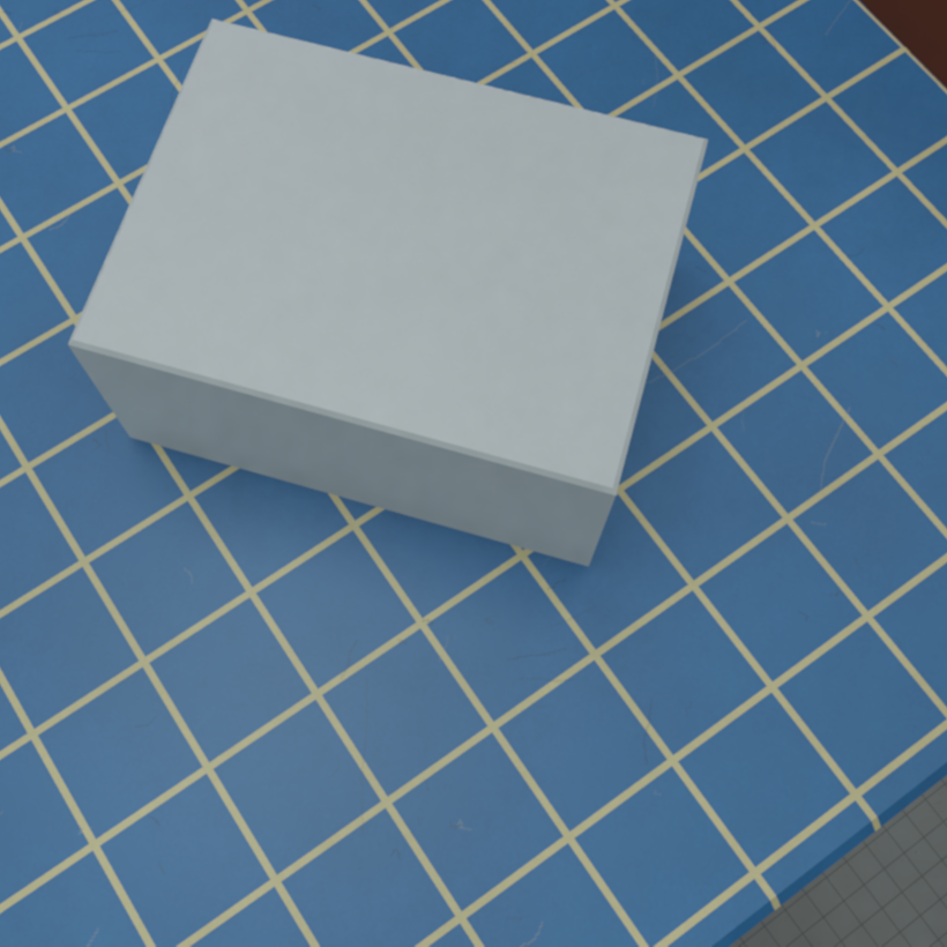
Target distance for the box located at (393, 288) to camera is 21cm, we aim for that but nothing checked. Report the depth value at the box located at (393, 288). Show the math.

True size ~ 9.3 cm
Edges: (125, 215), (652, 354)
Apparent size = sqrt((652 - 125)**2 + (354 - 215)**2) = 545 px
Focal length ~ 1270 px
Depth = focal length * true size / apparent size = 1270 * 9.3 / 545 = 21.7 cm
